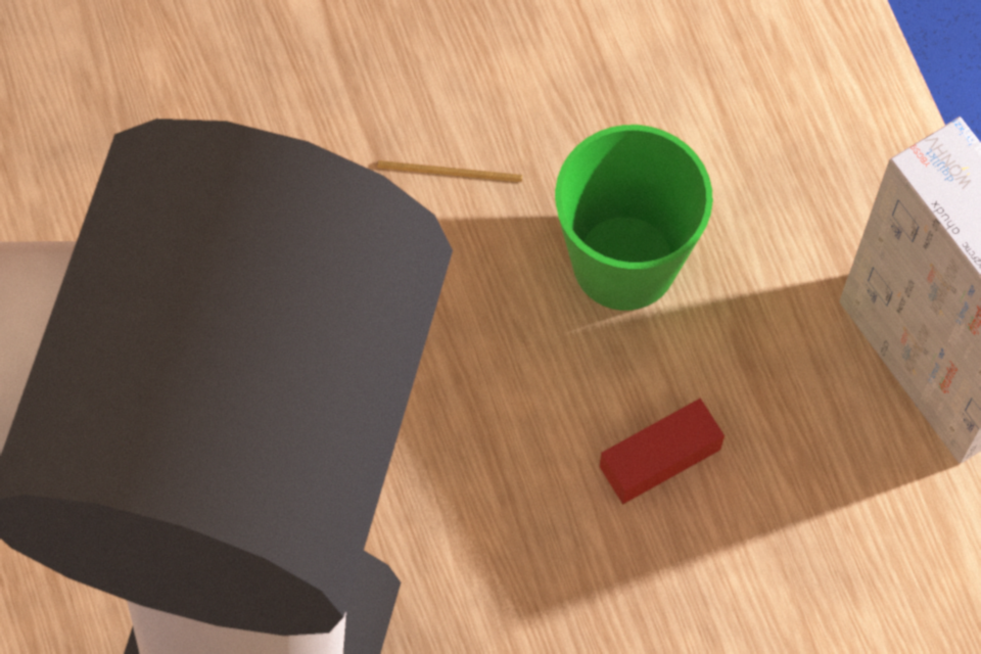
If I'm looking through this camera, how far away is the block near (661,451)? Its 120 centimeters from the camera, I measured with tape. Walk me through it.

Depth ≈ 120.0 cm (given)
So the depth is 120.0 cm.
